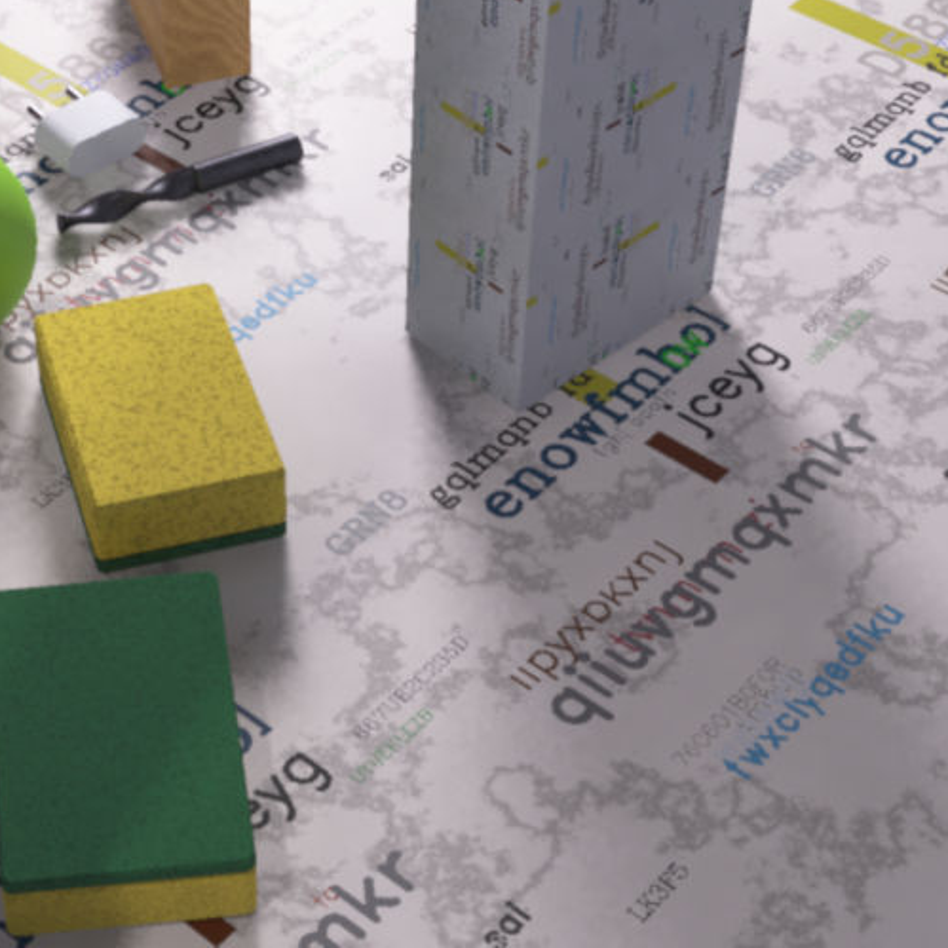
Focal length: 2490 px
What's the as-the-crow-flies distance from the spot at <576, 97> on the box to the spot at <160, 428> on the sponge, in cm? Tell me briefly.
Estimated: 17.6 centimetres.
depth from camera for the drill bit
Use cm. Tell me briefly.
Roughly 97.7 centimetres from the viewpoint.
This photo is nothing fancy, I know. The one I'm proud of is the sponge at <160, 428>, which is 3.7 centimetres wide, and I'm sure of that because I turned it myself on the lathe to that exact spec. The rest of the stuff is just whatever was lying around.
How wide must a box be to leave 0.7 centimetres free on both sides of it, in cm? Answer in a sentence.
It works out to 5.1 centimetres.
